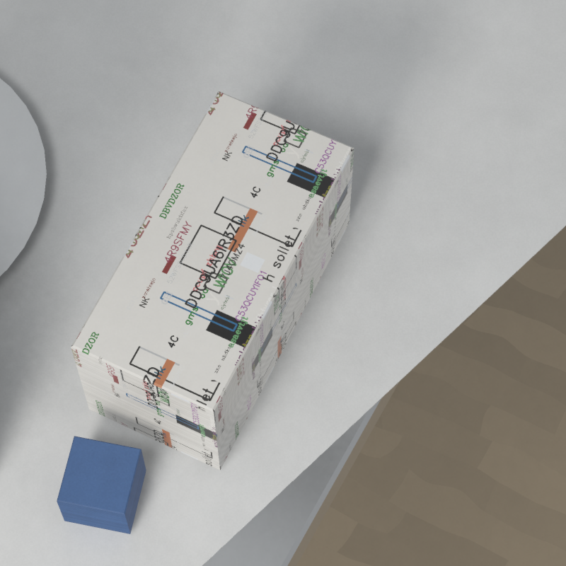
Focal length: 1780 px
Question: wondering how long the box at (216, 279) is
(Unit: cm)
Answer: 14.6 cm

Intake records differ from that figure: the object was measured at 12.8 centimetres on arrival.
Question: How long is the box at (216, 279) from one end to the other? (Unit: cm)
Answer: 12.8 cm

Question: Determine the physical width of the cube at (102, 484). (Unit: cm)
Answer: 2.9 cm

